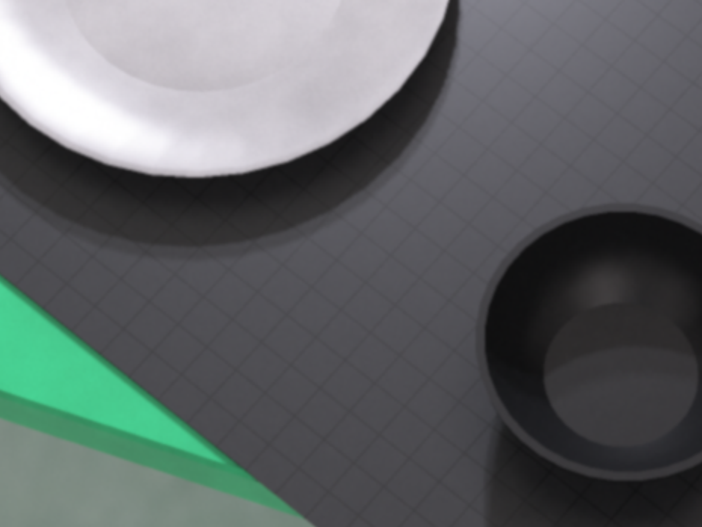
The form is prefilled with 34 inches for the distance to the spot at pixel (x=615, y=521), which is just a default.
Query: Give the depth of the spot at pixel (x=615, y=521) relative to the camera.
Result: It's about 45.7 inches away.
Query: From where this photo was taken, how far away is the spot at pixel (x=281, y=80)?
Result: Its depth is about 48.2 inches.
